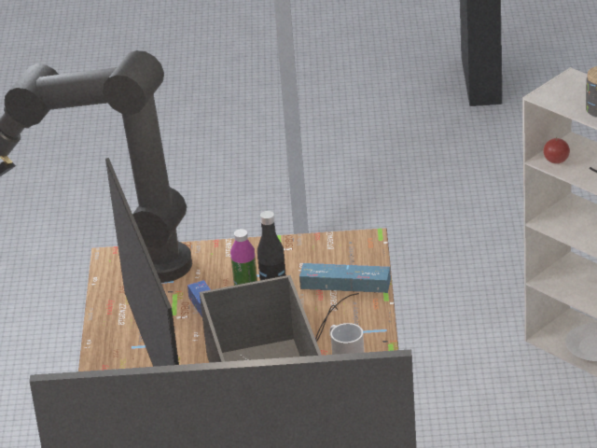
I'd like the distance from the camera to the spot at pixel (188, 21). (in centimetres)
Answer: 751cm
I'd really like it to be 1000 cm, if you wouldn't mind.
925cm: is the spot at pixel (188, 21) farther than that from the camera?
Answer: no
